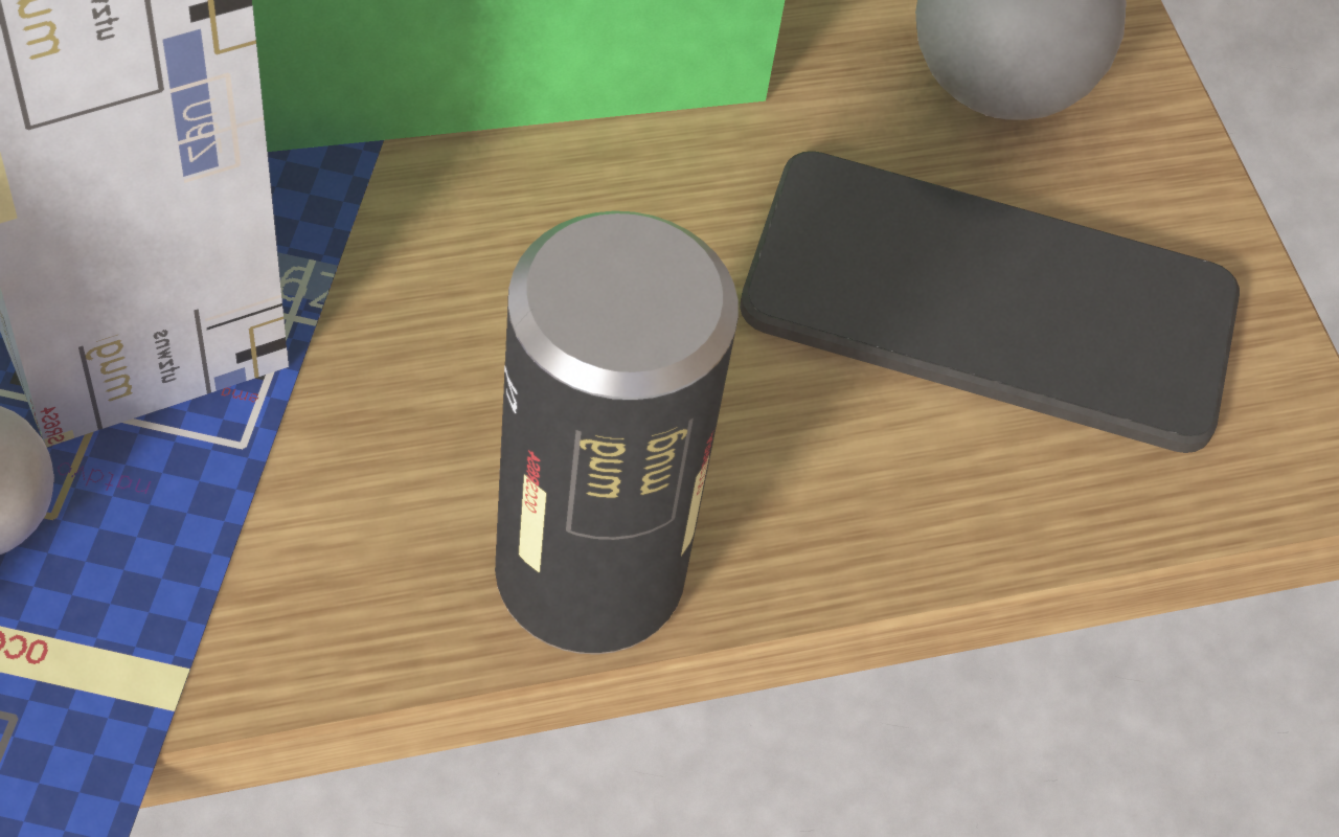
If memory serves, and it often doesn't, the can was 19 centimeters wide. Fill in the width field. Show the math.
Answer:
Distance ≈ 51.5 cm
Edges: (502, 411), (710, 453)
Apparent span = √((710 − 502)² + (453 − 411)²) = 212 px
Focal length ≈ 2140 px
Real span = distance × apparent span ÷ focal length = 51.5 × 212 ÷ 2140 = 5.1 cm
